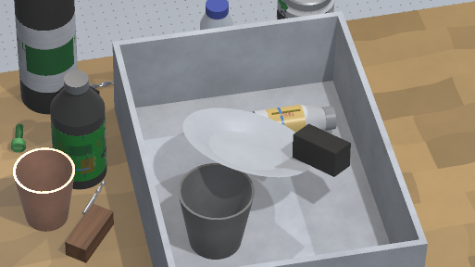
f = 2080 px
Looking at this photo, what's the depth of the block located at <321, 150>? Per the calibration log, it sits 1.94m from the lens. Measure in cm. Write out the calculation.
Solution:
Distance ≈ 194.0 cm (as stated)
No estimate is needed, so the answer is 194.0 cm.
